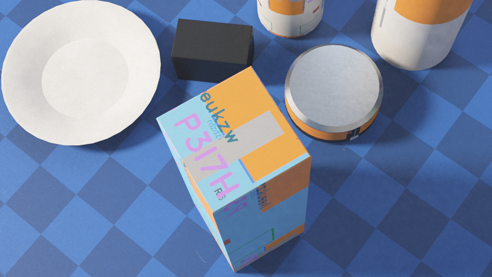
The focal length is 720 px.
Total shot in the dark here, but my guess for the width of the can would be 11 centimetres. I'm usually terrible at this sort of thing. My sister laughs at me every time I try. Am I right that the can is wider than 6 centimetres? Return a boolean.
True

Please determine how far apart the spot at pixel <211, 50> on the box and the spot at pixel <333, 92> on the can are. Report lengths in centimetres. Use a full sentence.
In the real scene, the spot at pixel <211, 50> on the box and the spot at pixel <333, 92> on the can are separated by 11 centimetres, point to point.

